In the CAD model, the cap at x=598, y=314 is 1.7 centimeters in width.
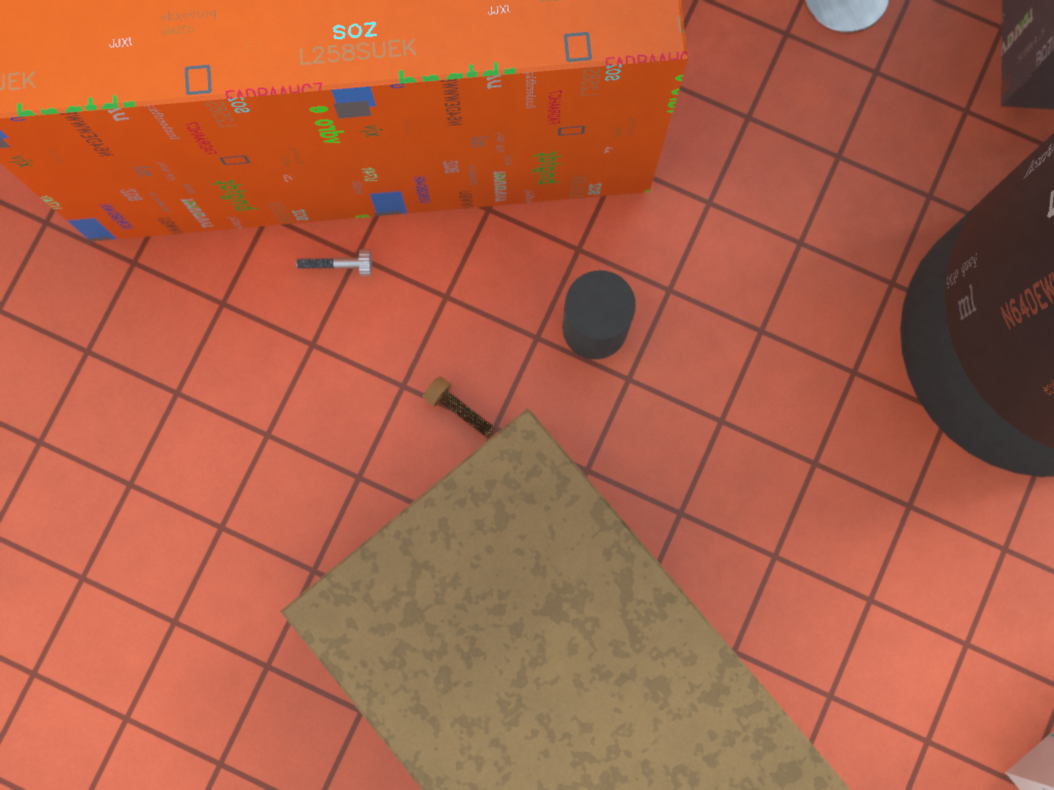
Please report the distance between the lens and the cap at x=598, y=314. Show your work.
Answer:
True span ≈ 1.7 cm (from the question)
Opposite edges: (565, 310), (632, 319)
Span in the image = √((632 − 565)² + (319 − 310)²) = 68 px
Focal length ≈ 1360 px
Depth = focal length × true span / span in the image = 1360 × 1.7 / 68 = 34.0 cm
